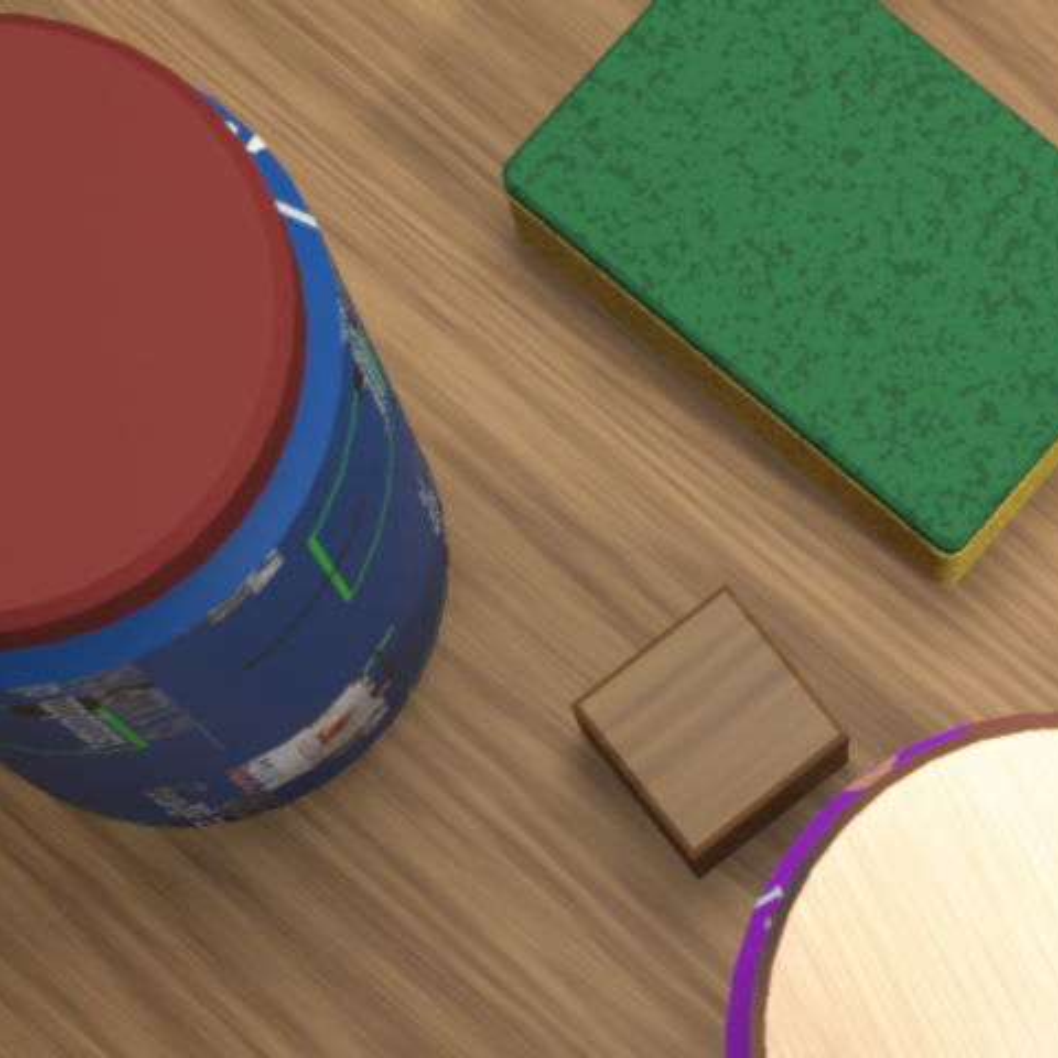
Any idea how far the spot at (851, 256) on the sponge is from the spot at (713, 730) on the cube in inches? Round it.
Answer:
3 inches
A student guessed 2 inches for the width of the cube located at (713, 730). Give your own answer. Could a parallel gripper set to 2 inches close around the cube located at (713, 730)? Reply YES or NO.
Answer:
YES
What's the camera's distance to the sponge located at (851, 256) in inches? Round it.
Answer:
22 inches
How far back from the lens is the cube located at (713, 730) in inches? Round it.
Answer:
21 inches
